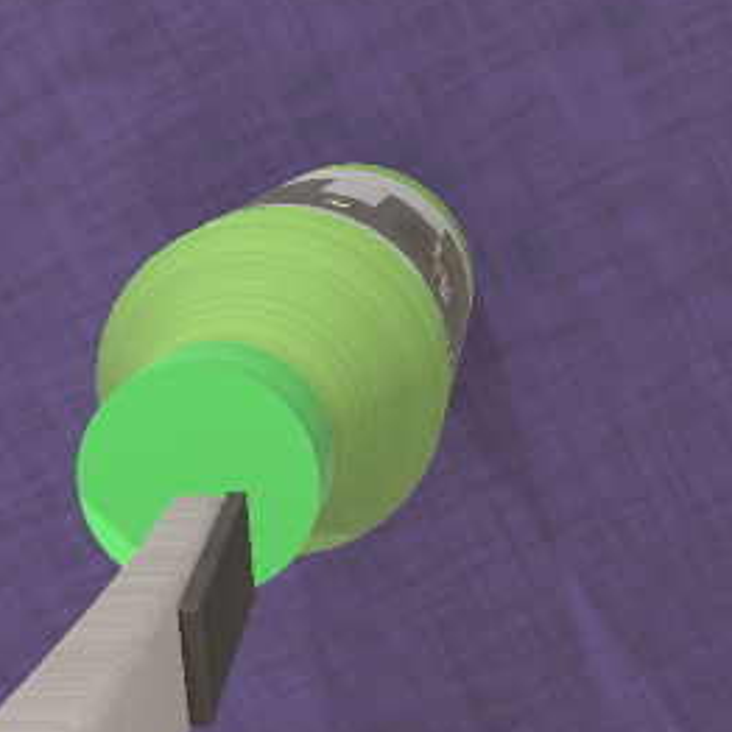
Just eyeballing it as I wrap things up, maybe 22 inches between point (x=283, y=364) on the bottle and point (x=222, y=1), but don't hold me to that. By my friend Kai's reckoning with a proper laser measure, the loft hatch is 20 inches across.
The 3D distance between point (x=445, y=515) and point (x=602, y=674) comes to 2.2 inches.
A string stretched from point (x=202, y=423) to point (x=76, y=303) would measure 6.4 inches.
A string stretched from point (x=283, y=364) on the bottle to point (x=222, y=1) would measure 5.9 inches.
